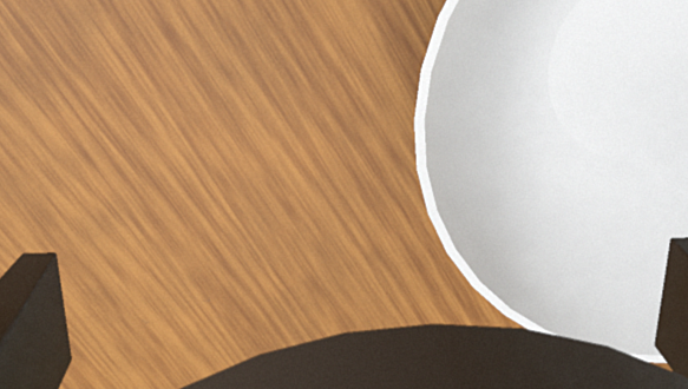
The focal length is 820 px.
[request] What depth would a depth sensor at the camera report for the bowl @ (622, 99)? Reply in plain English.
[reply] 315 millimeters from the camera.
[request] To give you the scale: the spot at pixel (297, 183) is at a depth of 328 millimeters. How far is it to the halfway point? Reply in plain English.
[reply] Going by the figure you gave, it's 164 millimeters.
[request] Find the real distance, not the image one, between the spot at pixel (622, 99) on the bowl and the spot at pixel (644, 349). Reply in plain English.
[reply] 93 millimeters
